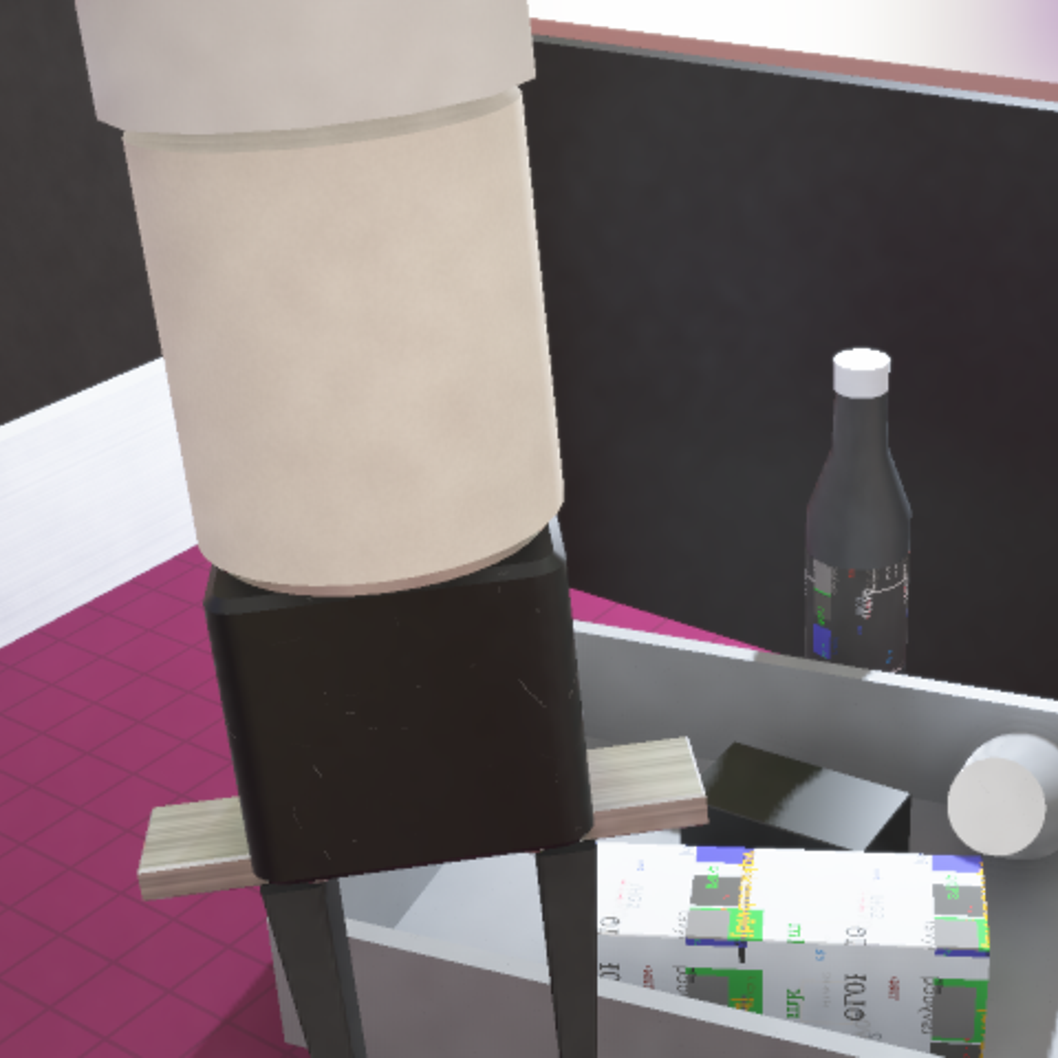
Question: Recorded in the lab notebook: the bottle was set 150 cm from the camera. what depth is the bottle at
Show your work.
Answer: Depth ≈ 150.0 cm (given)
There's nothing to calculate: the depth is 150.0 cm.
